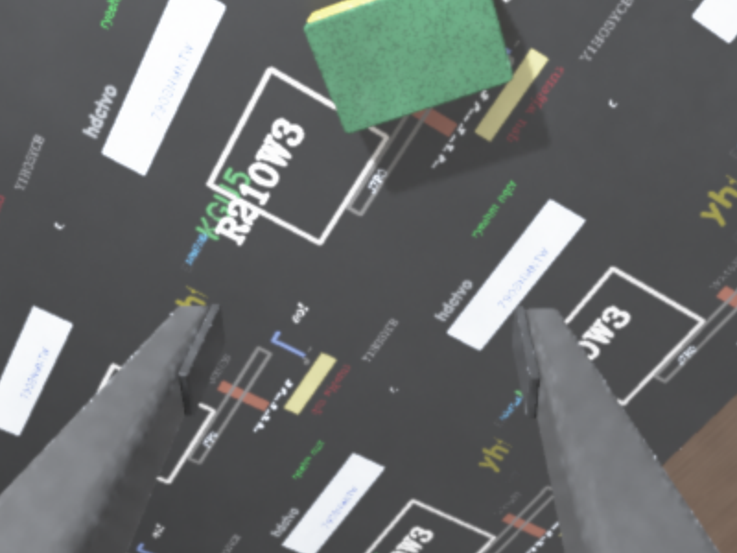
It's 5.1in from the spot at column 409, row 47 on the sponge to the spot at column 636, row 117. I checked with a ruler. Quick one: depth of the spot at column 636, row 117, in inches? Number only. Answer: 15.2
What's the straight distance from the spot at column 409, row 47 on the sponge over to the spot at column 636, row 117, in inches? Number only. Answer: 5.1
